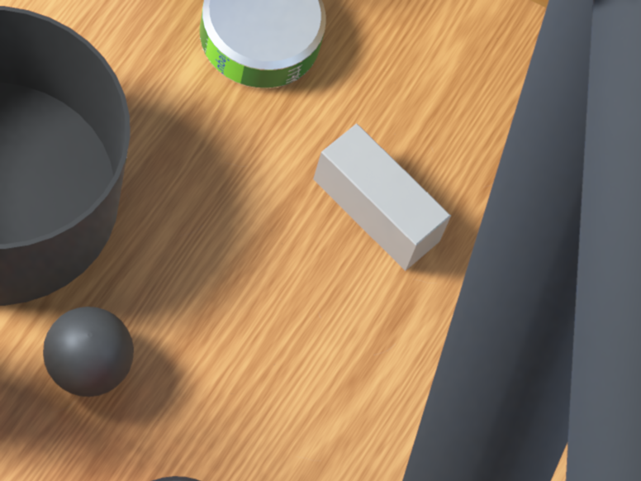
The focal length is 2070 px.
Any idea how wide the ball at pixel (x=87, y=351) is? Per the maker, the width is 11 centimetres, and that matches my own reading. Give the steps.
Actual span = 11.0 cm, as given
Answer: 11.0 cm
